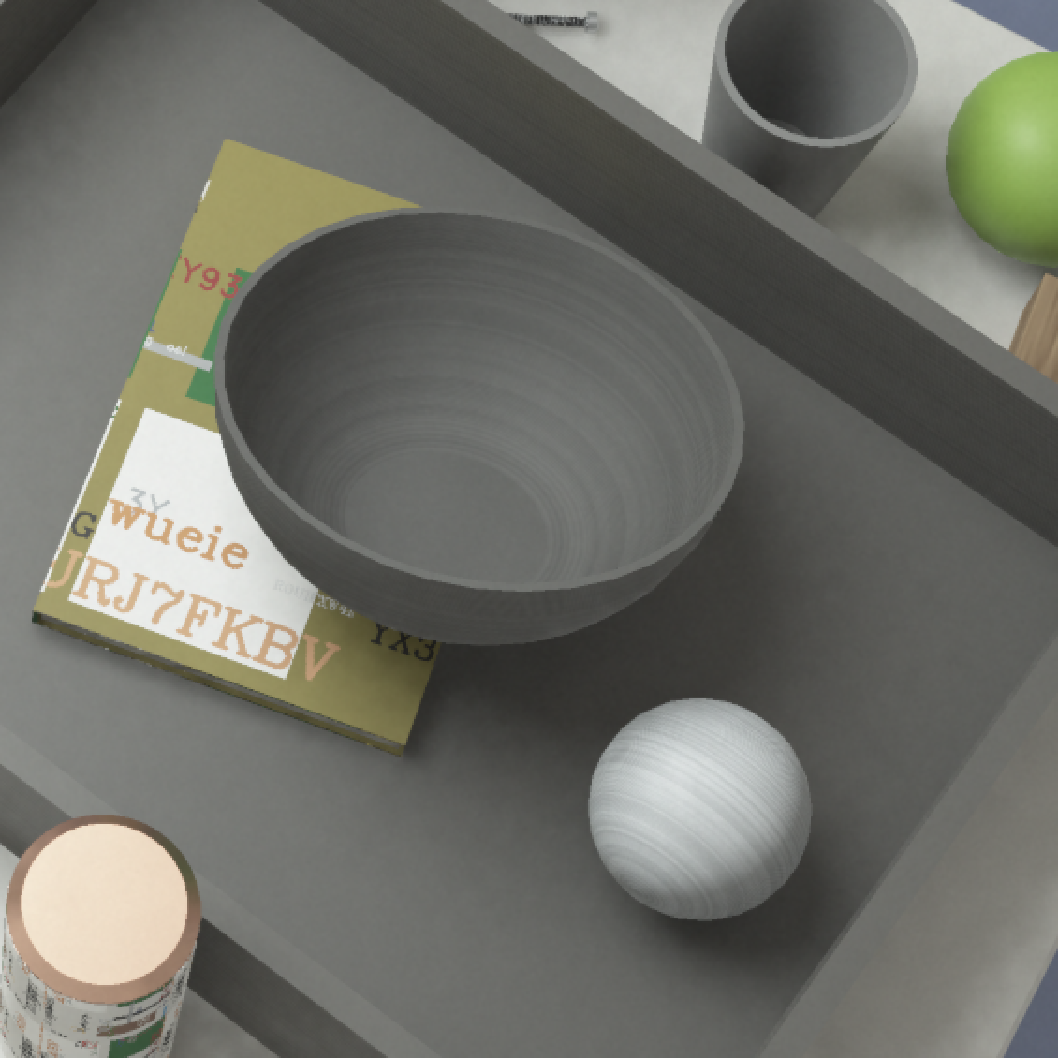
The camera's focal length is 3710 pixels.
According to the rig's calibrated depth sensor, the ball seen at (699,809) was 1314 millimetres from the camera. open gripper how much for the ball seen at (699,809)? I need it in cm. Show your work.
Depth = 131.4 cm (your figure)
Opposite edges: (621, 730), (778, 888)
Size in pixels = √((778 − 621)² + (888 − 730)²) = 223 px
Real size = depth × size in pixels ÷ focal length = 131.4 × 223 ÷ 3710 = 7.9 cm
